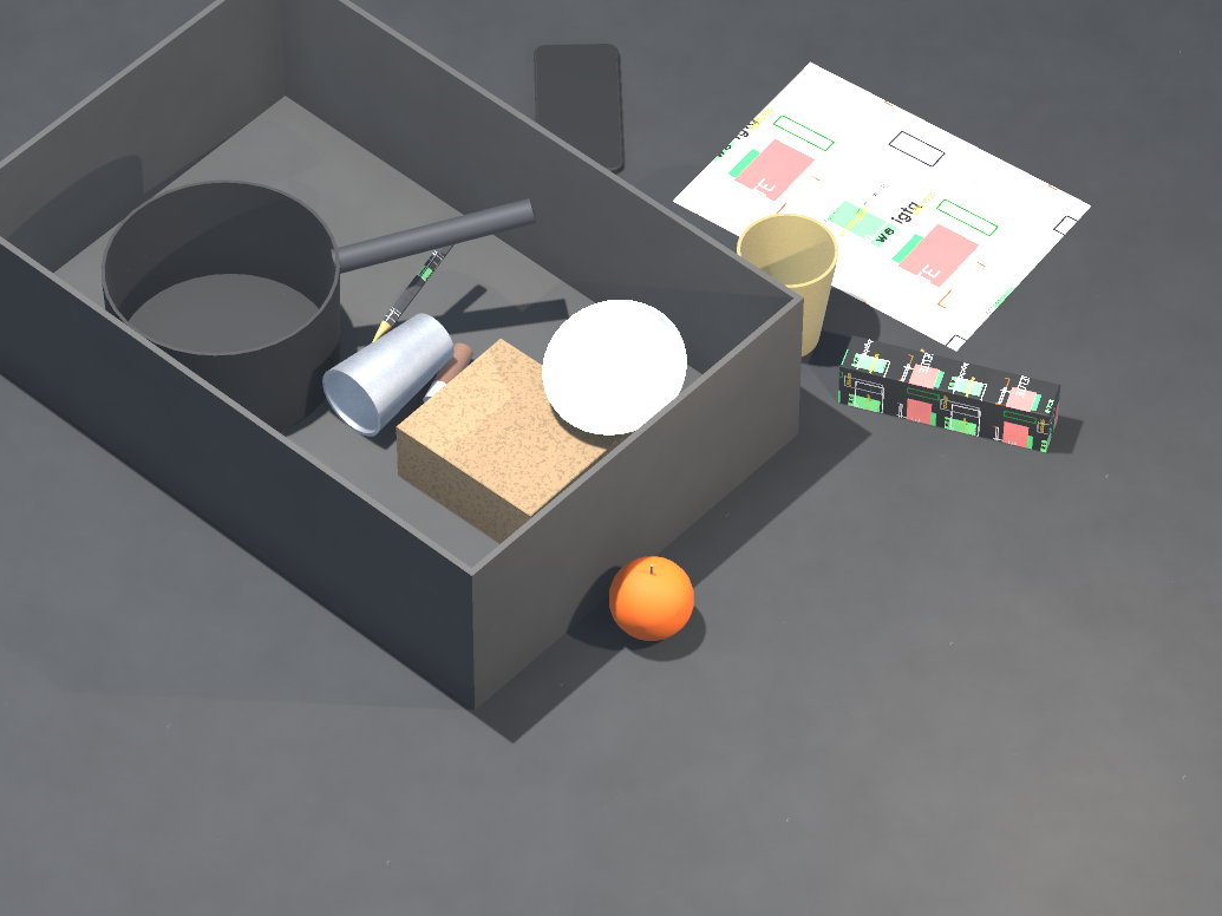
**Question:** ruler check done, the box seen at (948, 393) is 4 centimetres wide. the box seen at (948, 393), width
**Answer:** 4 centimetres

